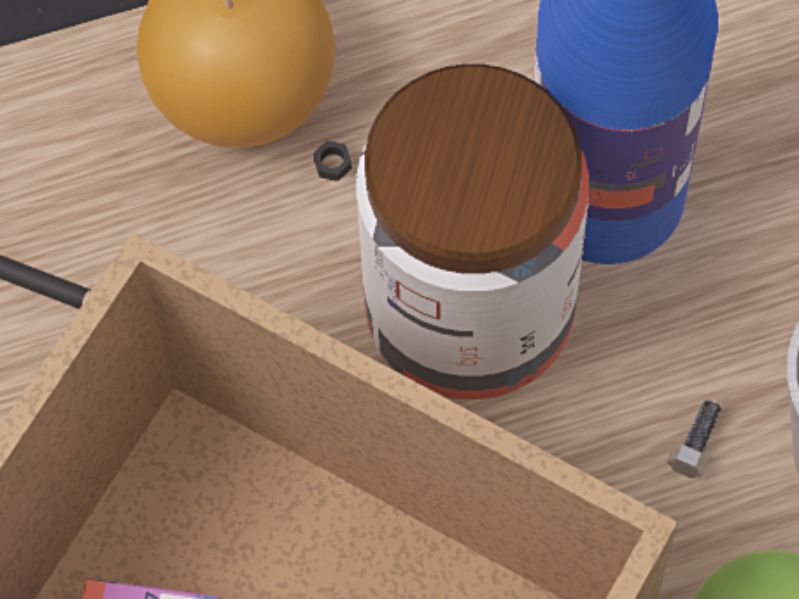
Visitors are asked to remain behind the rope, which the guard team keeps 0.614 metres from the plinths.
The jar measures 0.074 metres across.
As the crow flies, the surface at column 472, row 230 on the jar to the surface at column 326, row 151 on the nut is 0.161 metres.
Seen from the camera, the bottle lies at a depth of 0.872 metres.
